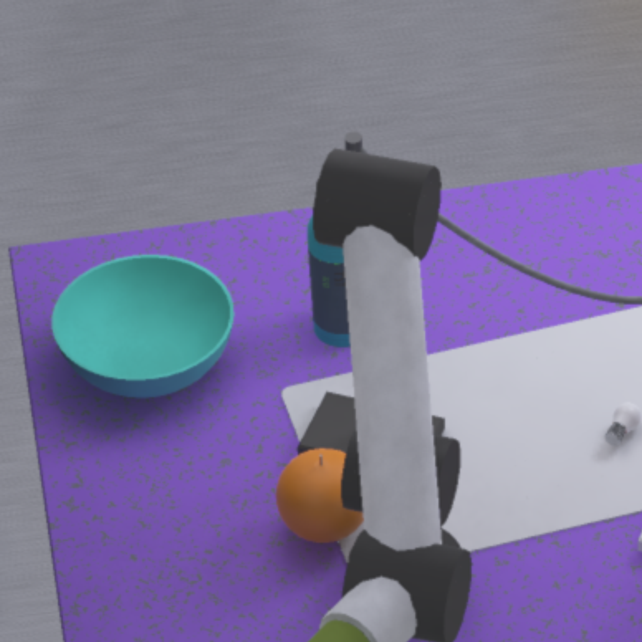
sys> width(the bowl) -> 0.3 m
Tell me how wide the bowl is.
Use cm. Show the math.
Real size ≈ 30.0 cm, as given
Answer: 30.0 cm
